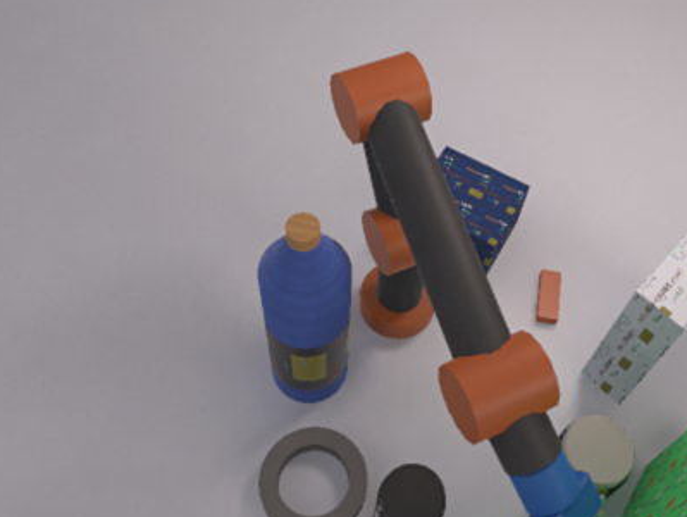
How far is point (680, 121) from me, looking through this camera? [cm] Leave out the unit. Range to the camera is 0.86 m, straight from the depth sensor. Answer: 86
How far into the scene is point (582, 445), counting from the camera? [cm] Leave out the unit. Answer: 60
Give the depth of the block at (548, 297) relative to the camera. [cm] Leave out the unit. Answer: 74
